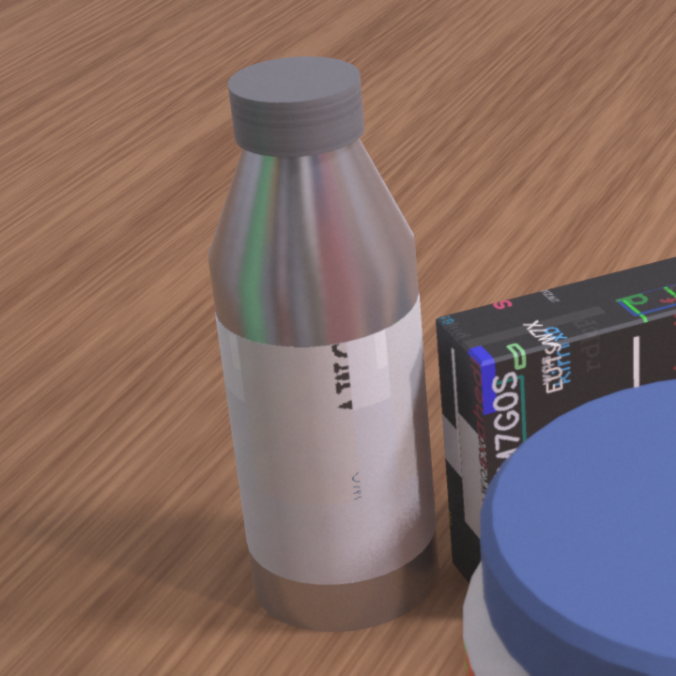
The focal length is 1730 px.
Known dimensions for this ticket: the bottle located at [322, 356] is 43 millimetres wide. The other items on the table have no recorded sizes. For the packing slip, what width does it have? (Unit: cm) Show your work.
Physical size = 4.3 cm (as stated)
There's nothing to calculate: the width is 4.3 cm.
